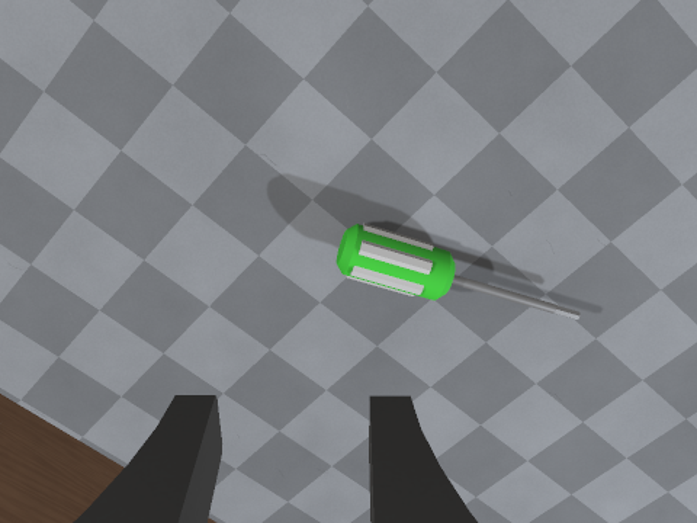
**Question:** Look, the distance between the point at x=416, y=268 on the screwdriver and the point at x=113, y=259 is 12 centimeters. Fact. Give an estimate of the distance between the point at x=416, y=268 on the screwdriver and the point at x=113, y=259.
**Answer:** 12 centimeters

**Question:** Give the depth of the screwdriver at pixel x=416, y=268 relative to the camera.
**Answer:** 25.7 centimeters

